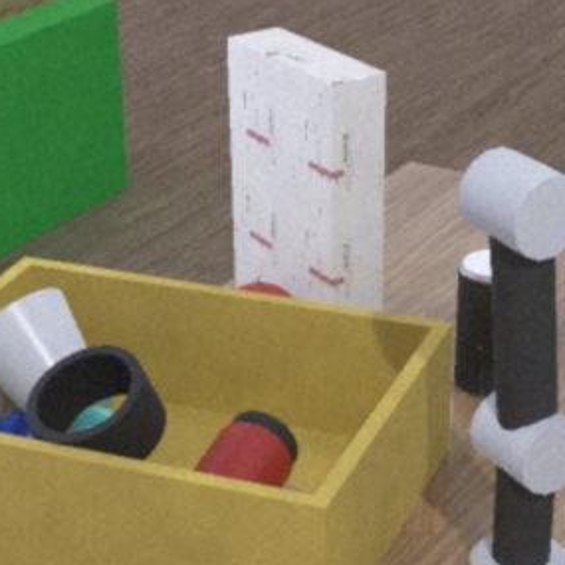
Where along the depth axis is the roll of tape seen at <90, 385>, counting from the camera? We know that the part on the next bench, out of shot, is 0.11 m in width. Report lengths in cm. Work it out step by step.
Actual span ~ 10.2 cm
Endpoints: (34, 385), (164, 410)
Span in pixels = sqrt((164 - 34)**2 + (410 - 385)**2) = 132 px
Focal length ~ 1650 px
Depth = focal length * actual span / span in pixels = 1650 * 10.2 / 132 = 127.5 cm
